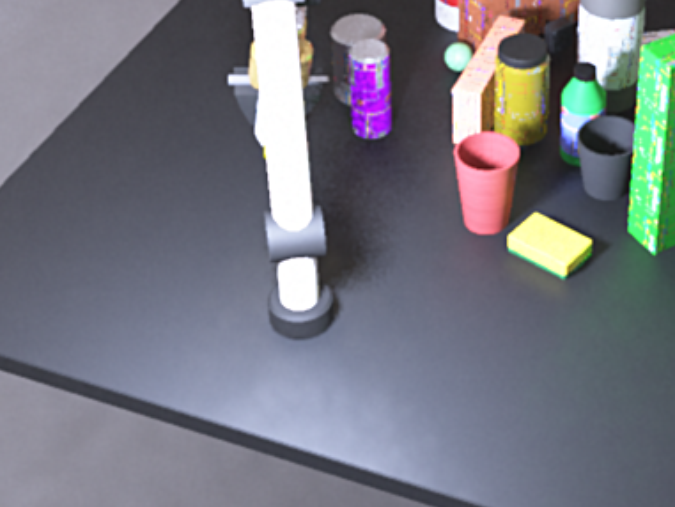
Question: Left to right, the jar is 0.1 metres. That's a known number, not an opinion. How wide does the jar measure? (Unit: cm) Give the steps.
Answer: Physical span = 10.0 cm (given)
So the width is 10.0 cm.
